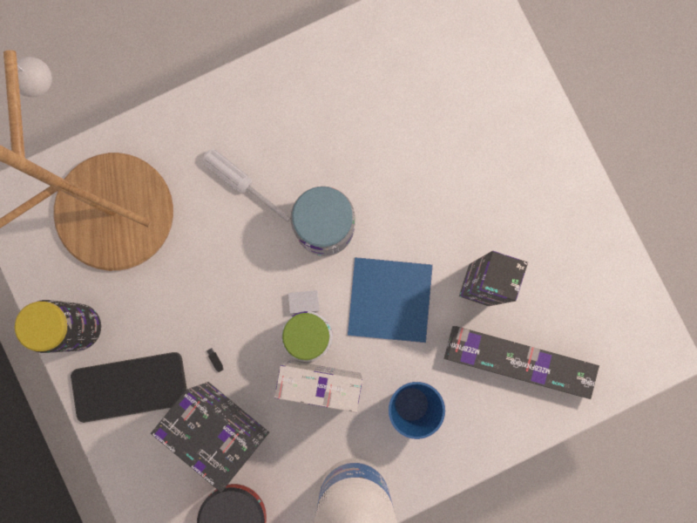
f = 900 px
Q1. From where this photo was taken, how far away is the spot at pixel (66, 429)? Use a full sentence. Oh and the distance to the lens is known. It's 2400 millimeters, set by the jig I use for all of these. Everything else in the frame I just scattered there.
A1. The depth of the spot at pixel (66, 429) is 2400 millimeters.

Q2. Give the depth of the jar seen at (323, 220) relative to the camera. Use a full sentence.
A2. The distance from the camera to the jar seen at (323, 220) is 1425 millimeters.

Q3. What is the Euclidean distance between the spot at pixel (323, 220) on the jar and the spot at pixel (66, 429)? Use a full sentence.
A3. Taking depth into account, the spot at pixel (323, 220) on the jar and the spot at pixel (66, 429) are 1314 millimeters apart.

